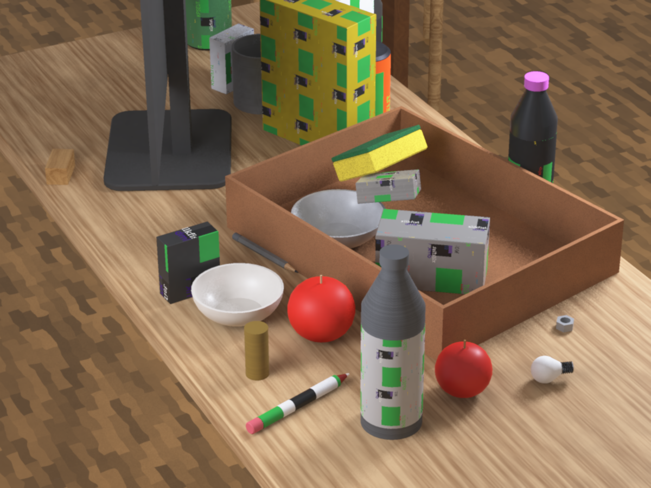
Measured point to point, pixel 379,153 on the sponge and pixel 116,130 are 0.44 m apart.
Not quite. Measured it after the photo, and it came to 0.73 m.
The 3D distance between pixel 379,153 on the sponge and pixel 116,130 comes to 0.73 m.
